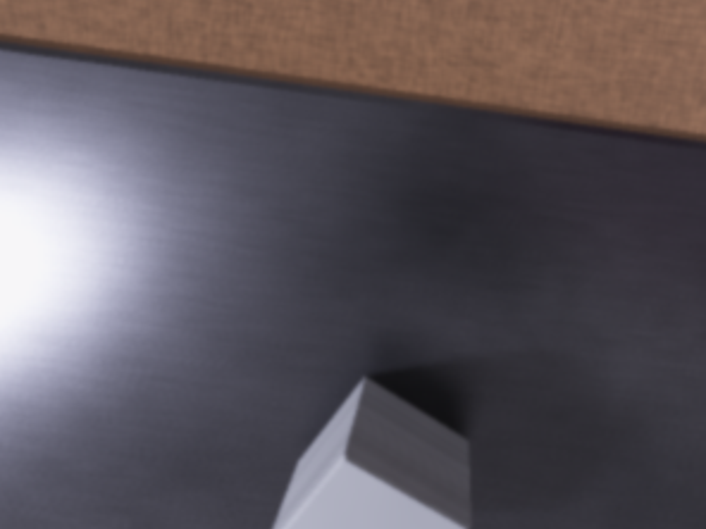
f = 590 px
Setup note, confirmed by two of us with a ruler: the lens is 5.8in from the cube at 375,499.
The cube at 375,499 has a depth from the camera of 5.8in.
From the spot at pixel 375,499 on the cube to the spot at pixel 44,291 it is 4.5in.
